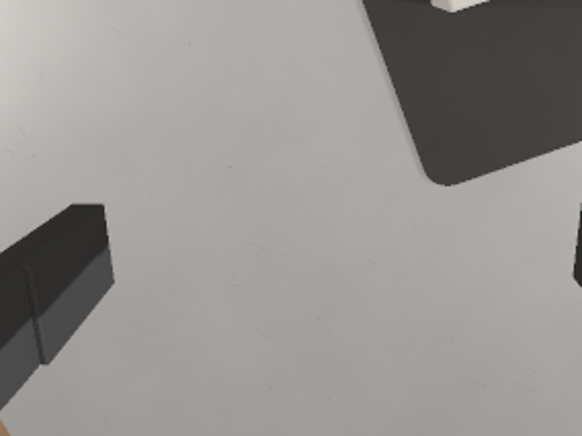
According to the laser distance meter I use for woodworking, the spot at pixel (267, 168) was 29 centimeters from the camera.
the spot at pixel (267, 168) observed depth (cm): 29
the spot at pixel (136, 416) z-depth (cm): 36.6
